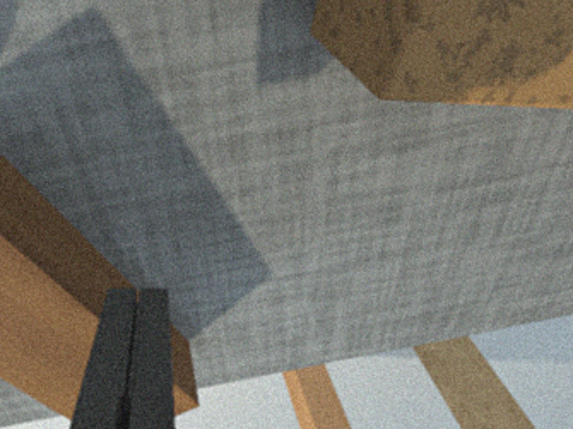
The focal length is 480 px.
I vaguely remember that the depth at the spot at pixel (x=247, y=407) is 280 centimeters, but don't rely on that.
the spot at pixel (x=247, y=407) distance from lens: 182.9 centimeters
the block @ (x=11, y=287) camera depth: 9.9 centimeters
